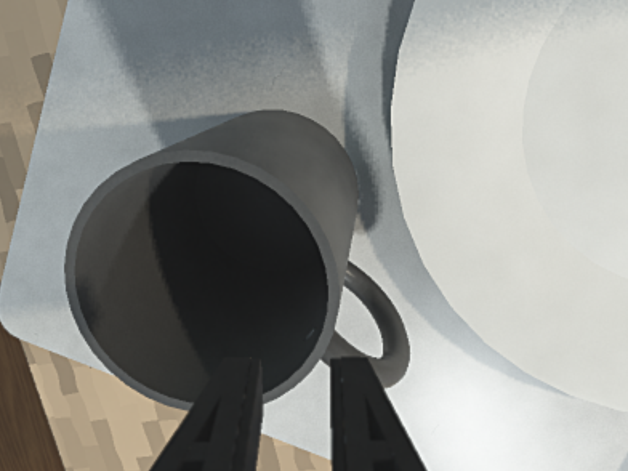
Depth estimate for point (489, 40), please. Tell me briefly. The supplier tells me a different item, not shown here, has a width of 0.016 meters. Somewhere near 0.236 meters.
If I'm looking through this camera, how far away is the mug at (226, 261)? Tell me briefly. 0.276 meters from the camera.
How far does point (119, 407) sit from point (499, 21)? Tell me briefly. Somewhere around 0.26 meters.
